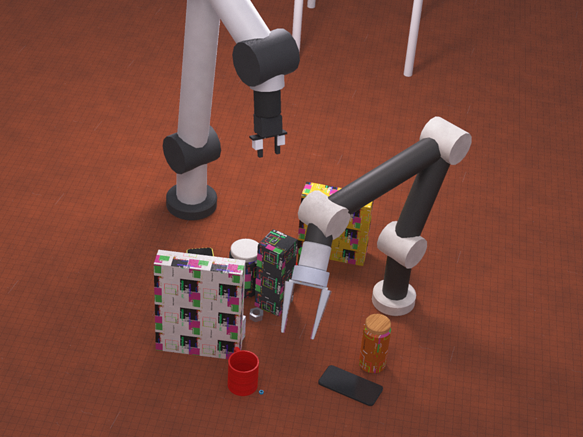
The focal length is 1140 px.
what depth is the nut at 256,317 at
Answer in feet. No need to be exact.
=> Approx. 9 feet
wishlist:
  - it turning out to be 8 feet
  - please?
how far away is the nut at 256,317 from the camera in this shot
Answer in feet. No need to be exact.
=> Approx. 9 feet
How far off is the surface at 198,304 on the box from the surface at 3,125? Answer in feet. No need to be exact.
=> Approx. 4 feet
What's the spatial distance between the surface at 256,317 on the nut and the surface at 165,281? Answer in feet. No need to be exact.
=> Approx. 1 foot
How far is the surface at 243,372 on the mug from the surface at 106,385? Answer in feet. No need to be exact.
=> Approx. 1 foot
